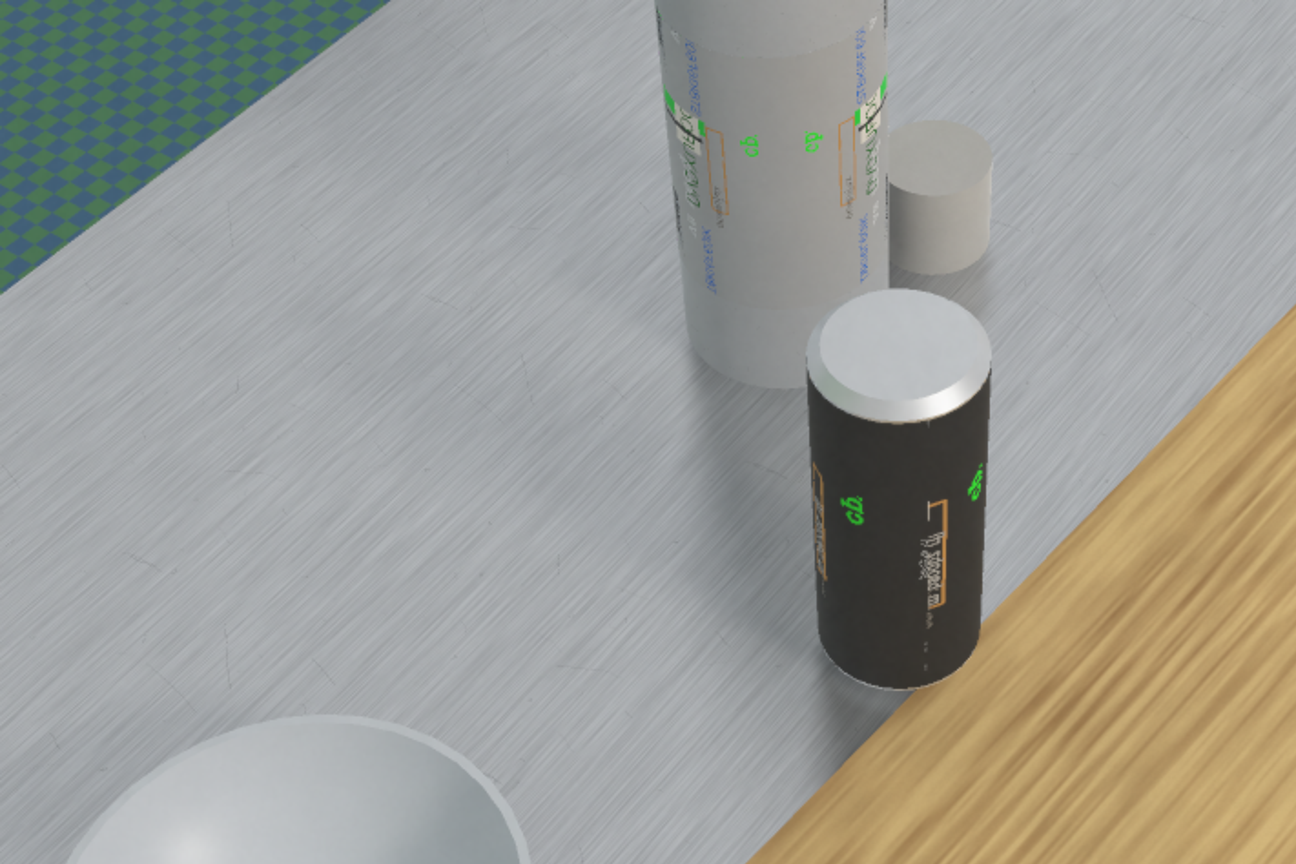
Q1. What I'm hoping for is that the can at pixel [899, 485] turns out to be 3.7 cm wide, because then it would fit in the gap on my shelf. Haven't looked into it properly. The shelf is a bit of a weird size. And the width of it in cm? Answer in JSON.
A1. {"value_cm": 5.1}

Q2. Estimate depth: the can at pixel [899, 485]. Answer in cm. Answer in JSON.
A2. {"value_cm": 65}

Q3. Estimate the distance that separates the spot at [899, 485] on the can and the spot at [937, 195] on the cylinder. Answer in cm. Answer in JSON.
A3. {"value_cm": 20.8}

